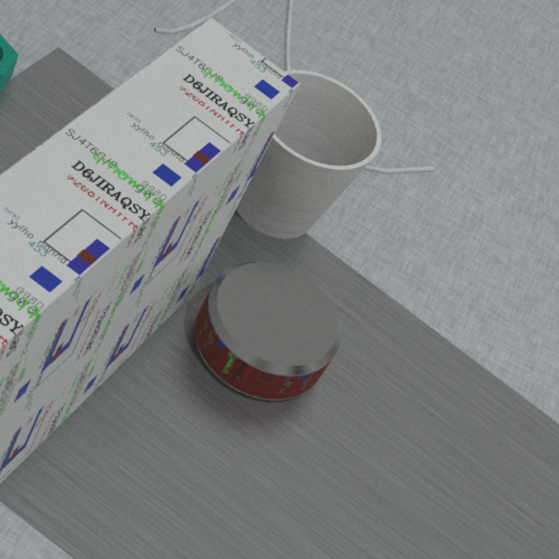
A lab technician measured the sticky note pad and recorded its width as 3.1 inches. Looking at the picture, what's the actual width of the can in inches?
3.3 inches.

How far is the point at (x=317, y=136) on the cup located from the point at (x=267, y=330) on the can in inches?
6.7 inches.

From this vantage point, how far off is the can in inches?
34.2 inches.

